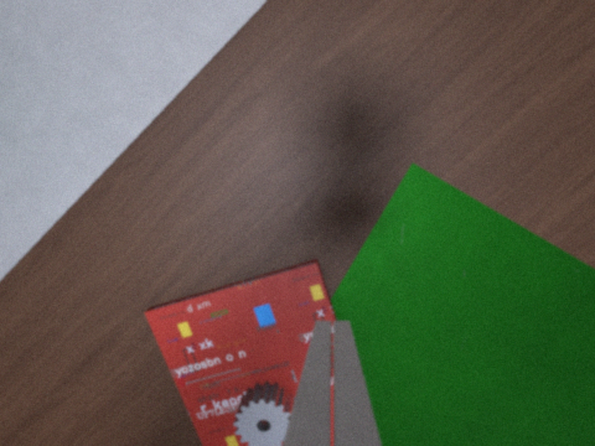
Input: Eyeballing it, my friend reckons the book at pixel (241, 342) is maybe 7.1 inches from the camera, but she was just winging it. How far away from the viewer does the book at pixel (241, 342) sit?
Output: Looks like 11.2 inches.
